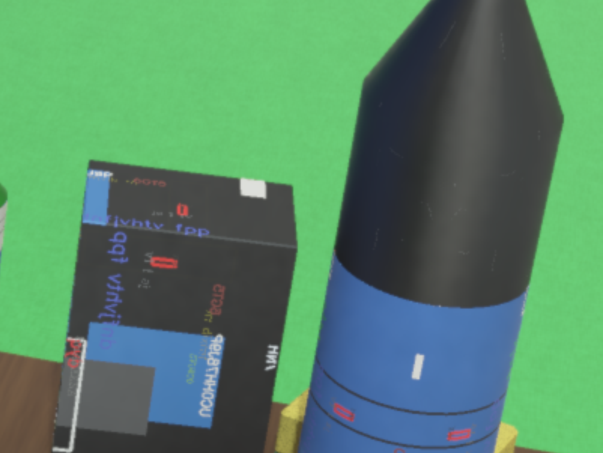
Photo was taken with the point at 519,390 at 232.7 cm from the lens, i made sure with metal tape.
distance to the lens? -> 232.7 cm
